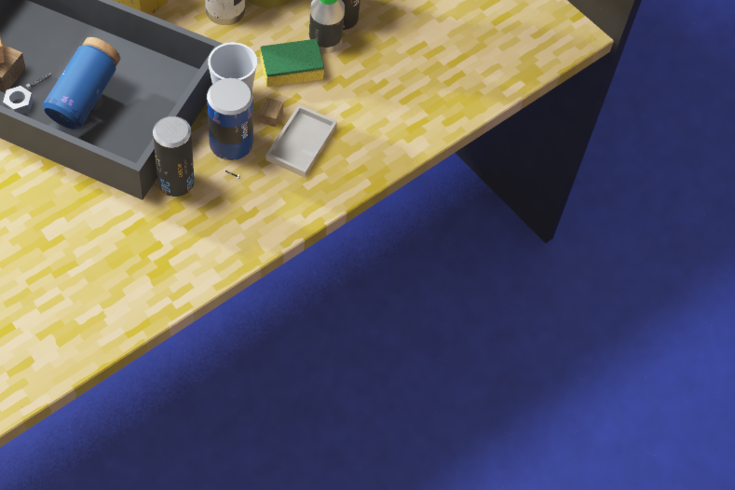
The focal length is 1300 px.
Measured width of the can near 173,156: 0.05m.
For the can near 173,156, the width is 0.05m.
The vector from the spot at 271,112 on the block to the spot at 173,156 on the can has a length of 0.21m.
